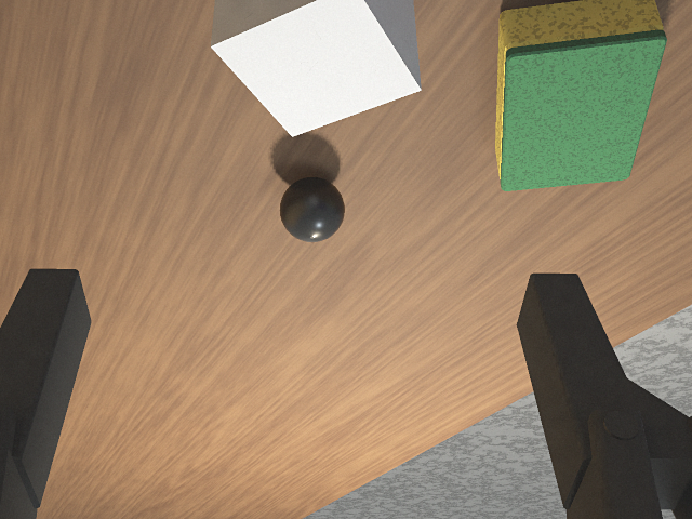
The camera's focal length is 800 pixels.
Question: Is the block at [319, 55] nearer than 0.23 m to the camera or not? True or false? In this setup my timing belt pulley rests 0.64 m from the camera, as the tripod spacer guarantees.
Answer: false

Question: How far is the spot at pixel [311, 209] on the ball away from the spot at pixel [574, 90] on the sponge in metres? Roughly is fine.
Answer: 0.16 m

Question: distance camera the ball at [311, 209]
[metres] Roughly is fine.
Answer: 0.47 m

